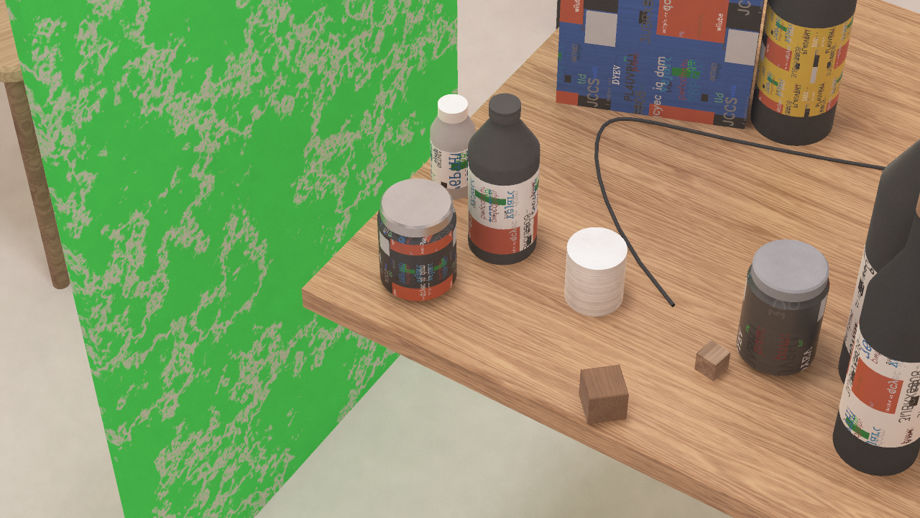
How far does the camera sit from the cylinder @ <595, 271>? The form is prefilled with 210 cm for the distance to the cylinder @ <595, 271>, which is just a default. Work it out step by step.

Actual size ≈ 8.4 cm
Edges: (593, 316), (598, 227)
Size in the image = √((598 − 593)² + (316 − 227)²) = 89 px
Focal length ≈ 1750 px
Depth = focal length × actual size ÷ size in the image = 1750 × 8.4 ÷ 89 = 165.2 cm
